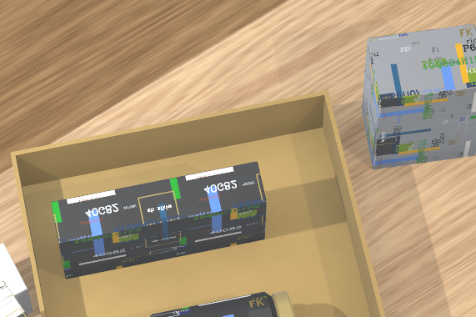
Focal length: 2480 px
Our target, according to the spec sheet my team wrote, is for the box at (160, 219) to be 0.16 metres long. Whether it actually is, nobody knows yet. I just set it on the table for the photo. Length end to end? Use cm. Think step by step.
Depth ~ 222.0 cm
Edge pixels: (58, 240), (265, 199)
Size in the image = sqrt((265 - 58)**2 + (240 - 199)**2) = 211 px
Actual size = depth * size in the image / focal length = 222.0 * 211 / 2480 = 18.9 cm
